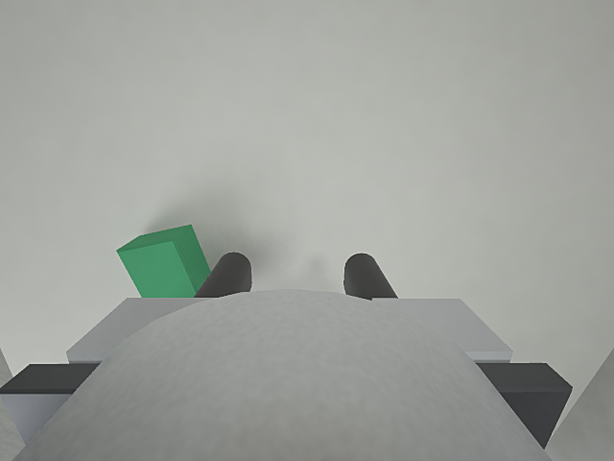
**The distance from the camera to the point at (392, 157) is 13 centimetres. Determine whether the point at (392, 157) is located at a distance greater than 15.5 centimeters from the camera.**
No.

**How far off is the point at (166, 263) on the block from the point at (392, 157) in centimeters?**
About 12.6 centimeters.

